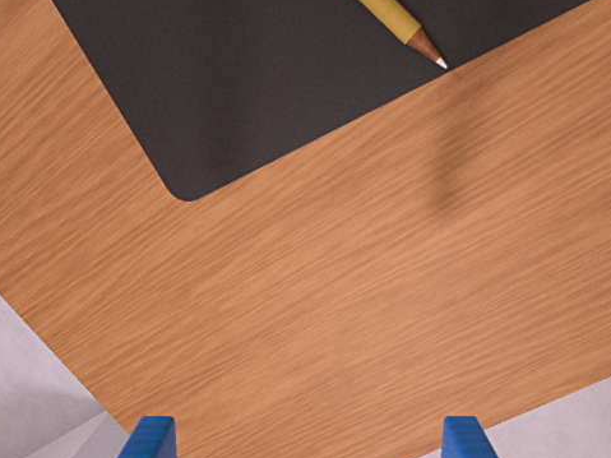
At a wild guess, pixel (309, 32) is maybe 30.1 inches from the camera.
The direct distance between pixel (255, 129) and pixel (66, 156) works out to 3.5 inches.
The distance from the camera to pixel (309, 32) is 7.8 inches.
